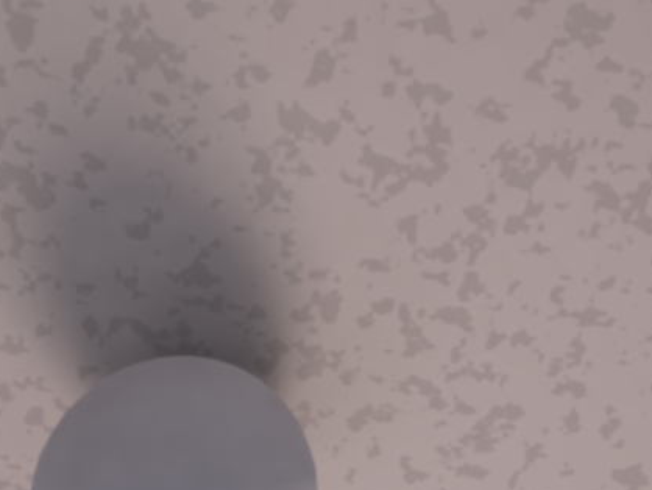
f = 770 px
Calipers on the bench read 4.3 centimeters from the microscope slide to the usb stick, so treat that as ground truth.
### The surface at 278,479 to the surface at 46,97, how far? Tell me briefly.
About 10.8 centimeters, straight-line.

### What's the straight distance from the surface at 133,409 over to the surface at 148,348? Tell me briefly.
approx 4.7 centimeters

